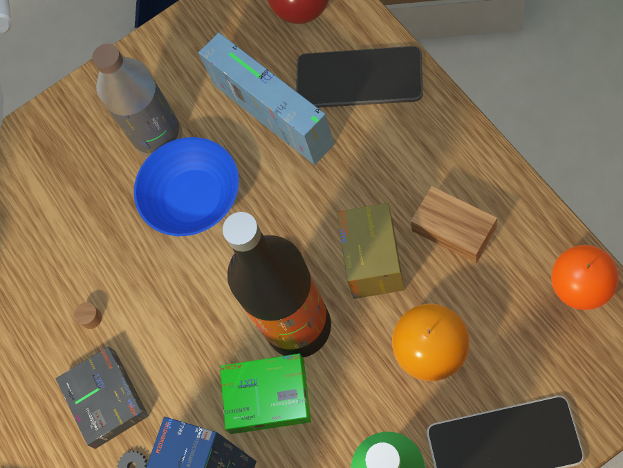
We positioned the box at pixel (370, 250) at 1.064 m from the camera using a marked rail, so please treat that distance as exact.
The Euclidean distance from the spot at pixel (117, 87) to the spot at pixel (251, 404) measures 0.374 m.
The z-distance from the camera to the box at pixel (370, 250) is 1.064 m.
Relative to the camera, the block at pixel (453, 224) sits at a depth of 1.095 m.
